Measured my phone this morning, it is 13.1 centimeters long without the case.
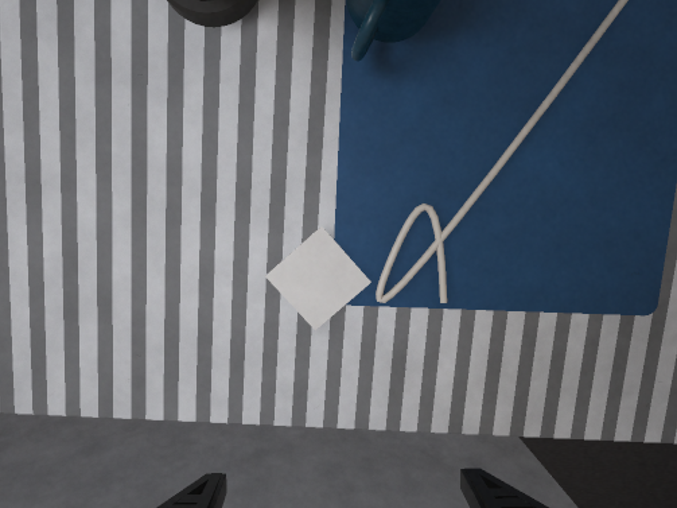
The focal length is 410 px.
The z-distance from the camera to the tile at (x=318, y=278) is 37.5 centimeters.
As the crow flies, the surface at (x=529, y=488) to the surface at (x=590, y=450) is 72 centimeters.
